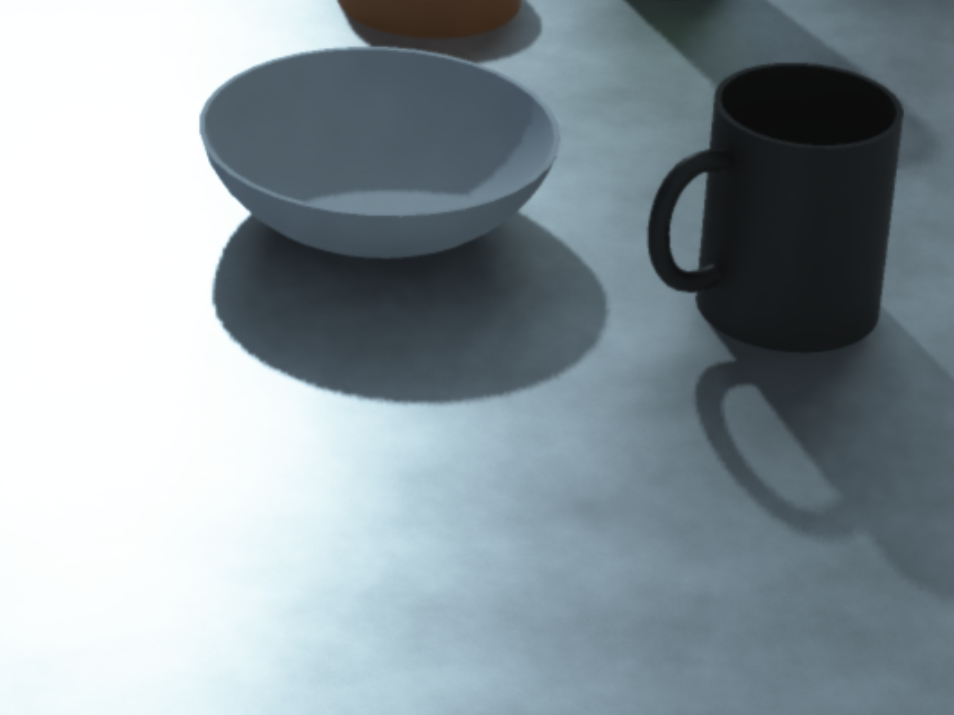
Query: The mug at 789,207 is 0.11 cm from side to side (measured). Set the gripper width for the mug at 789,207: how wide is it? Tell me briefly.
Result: It looks closer to 0.11 metres, so I'd double-check that 0.11 cm.
